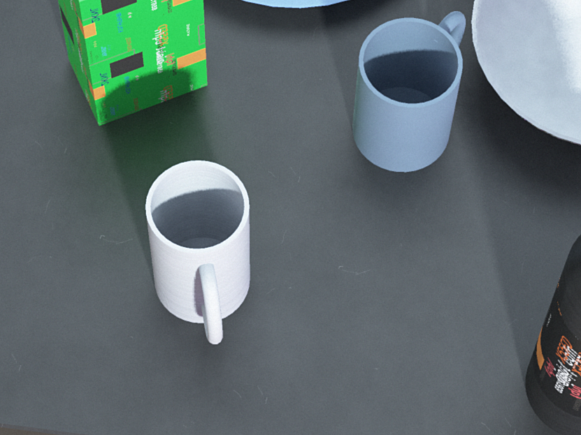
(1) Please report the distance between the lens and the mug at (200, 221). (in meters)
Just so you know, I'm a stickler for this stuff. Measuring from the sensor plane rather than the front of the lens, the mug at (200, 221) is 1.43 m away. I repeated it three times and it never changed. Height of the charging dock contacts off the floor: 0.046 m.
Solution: 1.43
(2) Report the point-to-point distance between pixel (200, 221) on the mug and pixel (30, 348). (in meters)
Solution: 0.16
